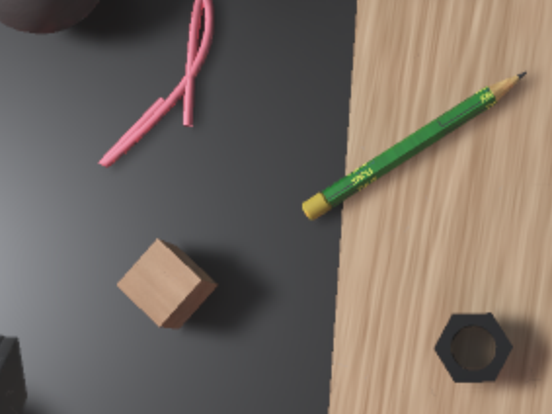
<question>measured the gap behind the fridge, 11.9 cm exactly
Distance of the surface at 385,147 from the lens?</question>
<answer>41.8 cm.</answer>
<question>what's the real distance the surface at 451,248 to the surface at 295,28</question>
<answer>Estimated: 11.3 cm.</answer>
